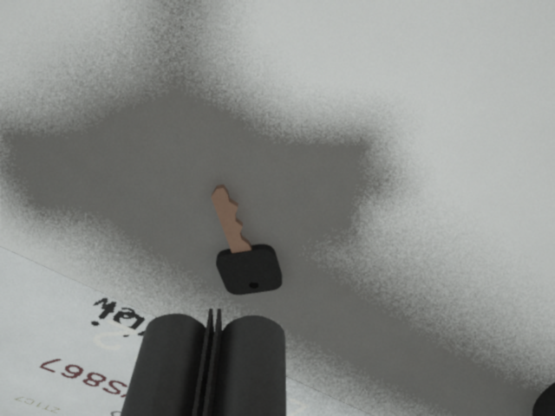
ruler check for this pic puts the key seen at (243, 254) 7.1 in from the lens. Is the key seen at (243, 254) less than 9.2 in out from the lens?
yes
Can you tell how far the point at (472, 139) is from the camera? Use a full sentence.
The camera sees the point at (472, 139) at a depth of 6 in.
